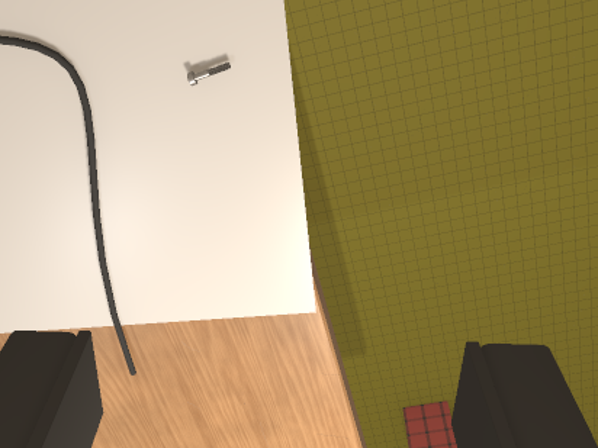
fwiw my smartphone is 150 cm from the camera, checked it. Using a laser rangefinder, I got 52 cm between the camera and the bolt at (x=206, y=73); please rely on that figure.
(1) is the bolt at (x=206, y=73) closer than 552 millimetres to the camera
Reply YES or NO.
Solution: YES.
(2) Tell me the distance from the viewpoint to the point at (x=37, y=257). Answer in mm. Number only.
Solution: 613
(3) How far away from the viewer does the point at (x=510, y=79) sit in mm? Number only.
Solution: 1735
